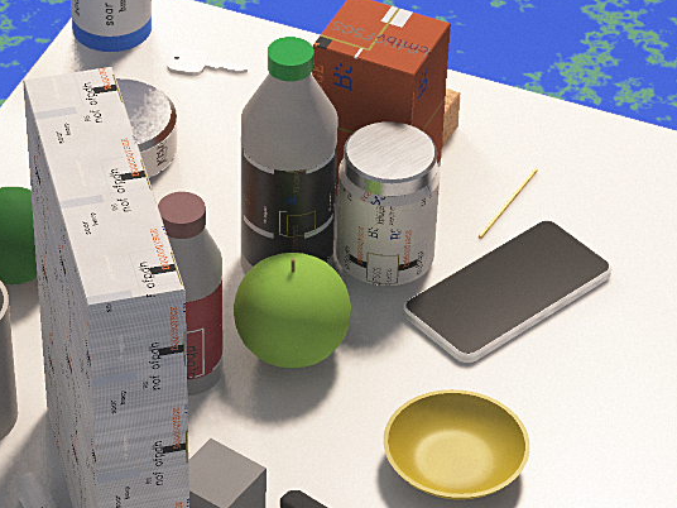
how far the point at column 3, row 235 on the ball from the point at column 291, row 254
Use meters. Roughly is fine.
0.2 meters
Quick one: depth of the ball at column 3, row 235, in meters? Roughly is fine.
1.7 meters
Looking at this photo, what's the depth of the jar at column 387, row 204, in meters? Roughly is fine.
1.7 meters
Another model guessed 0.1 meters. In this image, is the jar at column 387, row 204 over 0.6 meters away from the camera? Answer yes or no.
yes
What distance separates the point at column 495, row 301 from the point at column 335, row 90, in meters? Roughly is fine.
0.2 meters
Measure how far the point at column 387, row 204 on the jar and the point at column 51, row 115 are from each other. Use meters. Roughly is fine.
0.3 meters
